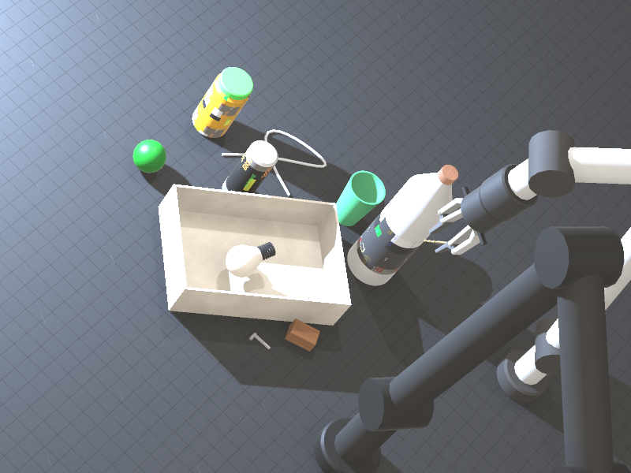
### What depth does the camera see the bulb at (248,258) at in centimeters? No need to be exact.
I'd estimate 327 cm.

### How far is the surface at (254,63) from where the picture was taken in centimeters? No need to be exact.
Roughly 359 cm from the viewpoint.

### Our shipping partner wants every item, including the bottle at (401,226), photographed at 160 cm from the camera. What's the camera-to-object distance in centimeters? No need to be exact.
About 329 cm.

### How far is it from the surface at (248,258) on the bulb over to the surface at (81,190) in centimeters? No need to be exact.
Looks like 30 cm.

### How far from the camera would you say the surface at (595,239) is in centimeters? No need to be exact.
262 cm from the camera.

